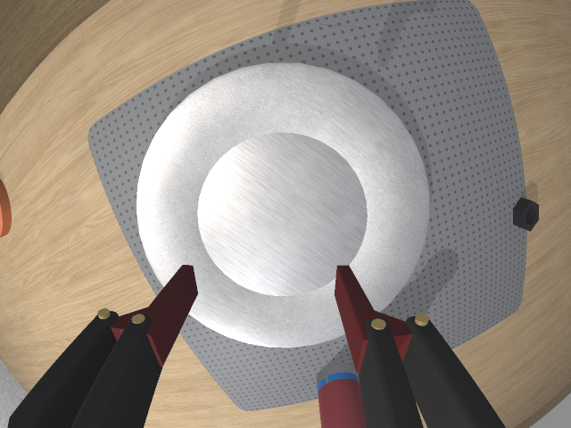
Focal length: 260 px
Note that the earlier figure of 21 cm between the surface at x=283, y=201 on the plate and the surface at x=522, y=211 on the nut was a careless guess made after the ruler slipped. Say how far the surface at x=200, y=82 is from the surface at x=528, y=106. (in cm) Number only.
33.9

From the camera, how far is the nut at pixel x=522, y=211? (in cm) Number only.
19.9

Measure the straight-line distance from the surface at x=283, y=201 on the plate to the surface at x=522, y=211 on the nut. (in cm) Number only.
25.2

